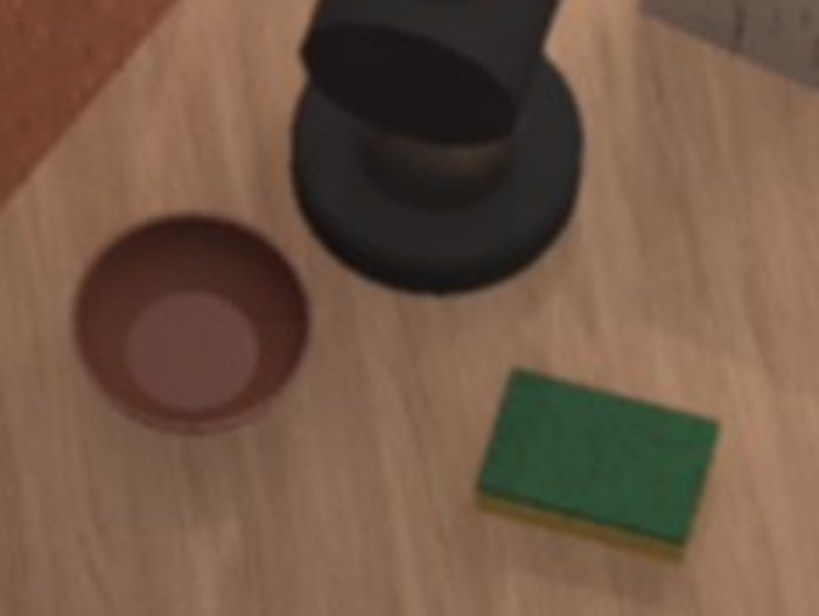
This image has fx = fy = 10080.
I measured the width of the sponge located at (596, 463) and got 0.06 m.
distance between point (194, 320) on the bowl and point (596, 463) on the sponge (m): 0.18
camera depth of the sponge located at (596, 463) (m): 3.98
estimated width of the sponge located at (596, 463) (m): 0.06
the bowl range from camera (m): 4.03
